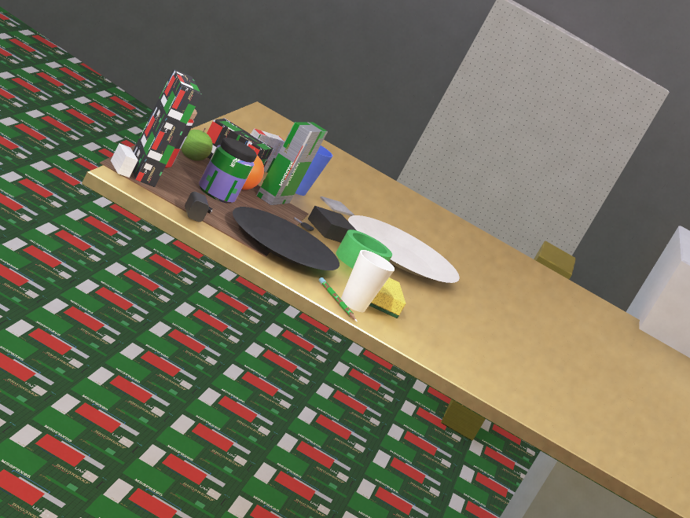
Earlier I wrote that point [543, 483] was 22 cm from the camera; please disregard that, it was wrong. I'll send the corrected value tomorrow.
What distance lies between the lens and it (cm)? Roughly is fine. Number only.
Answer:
382
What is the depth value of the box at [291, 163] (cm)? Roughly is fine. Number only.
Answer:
305
